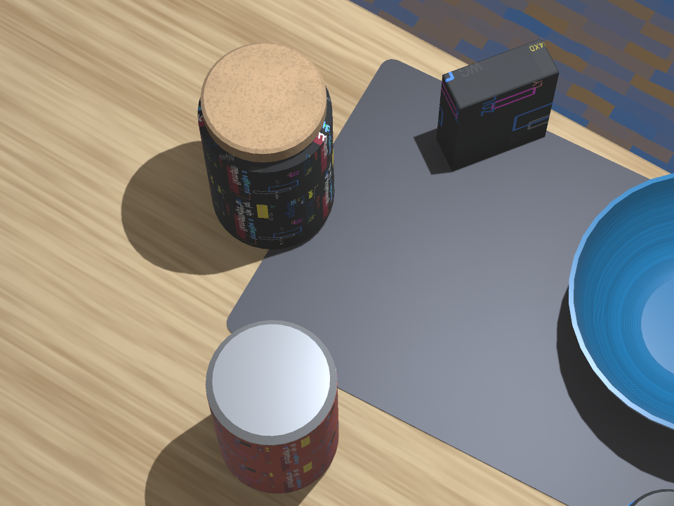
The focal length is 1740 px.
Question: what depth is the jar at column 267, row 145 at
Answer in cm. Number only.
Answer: 99.9

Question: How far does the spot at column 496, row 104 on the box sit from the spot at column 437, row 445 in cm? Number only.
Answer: 21.4

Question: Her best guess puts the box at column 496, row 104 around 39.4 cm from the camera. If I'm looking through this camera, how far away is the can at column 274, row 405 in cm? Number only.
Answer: 97

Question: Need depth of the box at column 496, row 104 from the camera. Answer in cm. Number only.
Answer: 107.9

